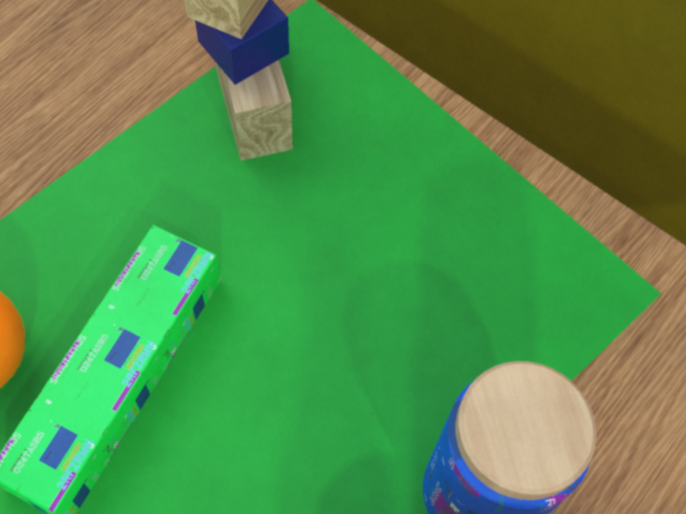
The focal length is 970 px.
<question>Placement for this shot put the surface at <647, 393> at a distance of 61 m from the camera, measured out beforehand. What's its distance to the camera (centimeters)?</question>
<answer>61 m can't be right. It looks like about 60.7 cm.</answer>
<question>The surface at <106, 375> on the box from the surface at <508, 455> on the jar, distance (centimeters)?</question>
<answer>24.2 cm</answer>
